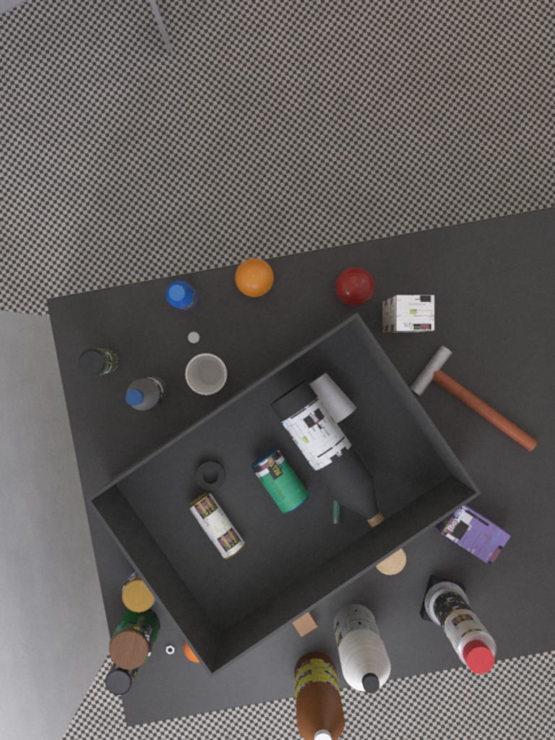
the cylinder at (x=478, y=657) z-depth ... 1.4 m
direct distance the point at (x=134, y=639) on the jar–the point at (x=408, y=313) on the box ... 0.81 m
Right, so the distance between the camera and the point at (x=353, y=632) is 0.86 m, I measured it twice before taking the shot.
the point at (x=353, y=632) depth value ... 0.86 m
